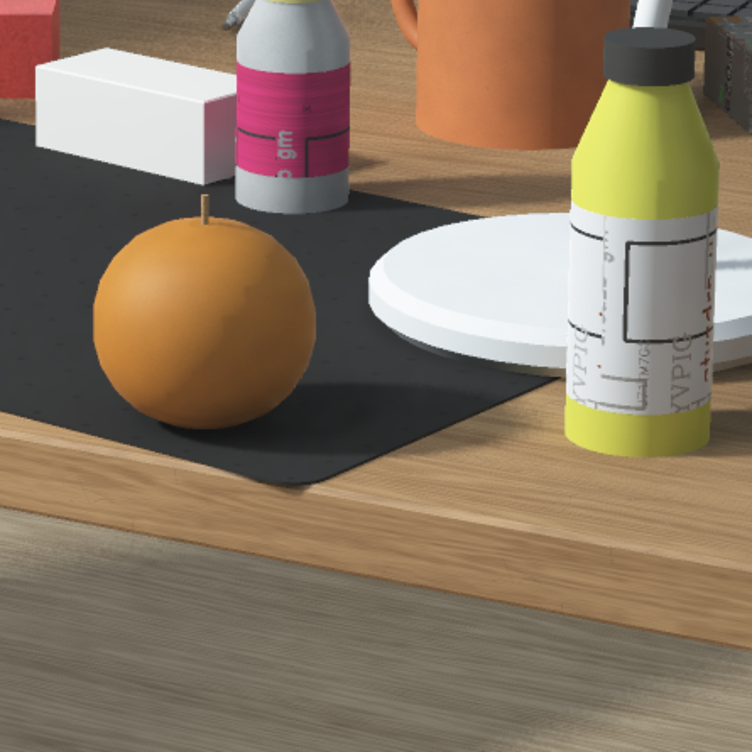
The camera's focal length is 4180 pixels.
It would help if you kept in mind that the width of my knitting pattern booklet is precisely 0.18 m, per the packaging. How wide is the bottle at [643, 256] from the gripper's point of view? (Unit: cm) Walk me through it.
Depth ≈ 139.2 cm
Edge pixels: (569, 240), (715, 244)
Span in the image = √((715 - 569)² + (244 - 240)²) = 146 px
Actual span = depth × span in the image / focal length = 139.2 × 146 / 4180 = 4.9 cm
